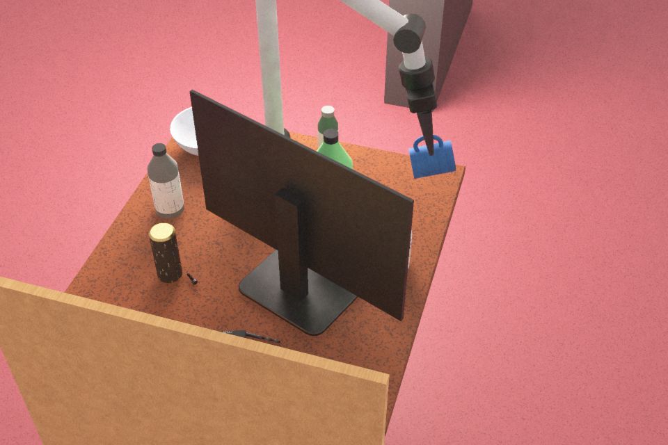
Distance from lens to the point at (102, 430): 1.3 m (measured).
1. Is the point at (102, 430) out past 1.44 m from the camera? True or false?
False
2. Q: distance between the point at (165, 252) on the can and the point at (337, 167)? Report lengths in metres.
0.34 m
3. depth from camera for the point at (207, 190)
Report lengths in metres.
1.34 m
